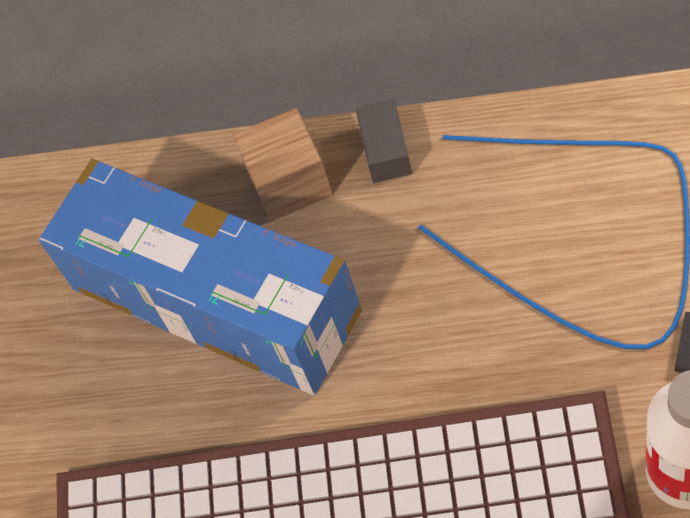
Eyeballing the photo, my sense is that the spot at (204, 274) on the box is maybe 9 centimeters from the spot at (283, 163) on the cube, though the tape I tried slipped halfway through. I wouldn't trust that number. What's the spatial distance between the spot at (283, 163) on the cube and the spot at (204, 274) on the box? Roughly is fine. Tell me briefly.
I get 11 centimeters.
